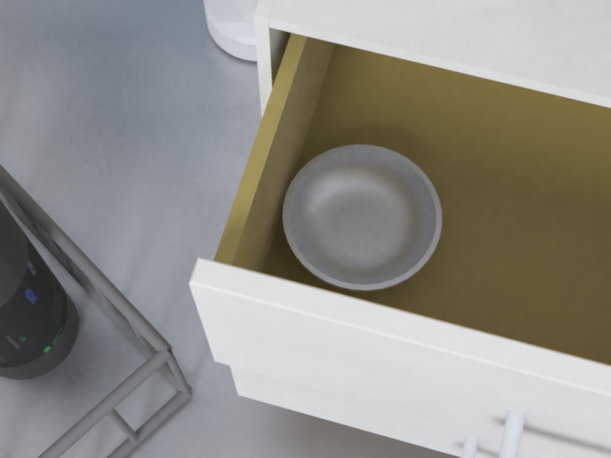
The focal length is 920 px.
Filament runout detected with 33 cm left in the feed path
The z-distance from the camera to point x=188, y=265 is 79 cm.
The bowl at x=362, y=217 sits 51 cm from the camera.
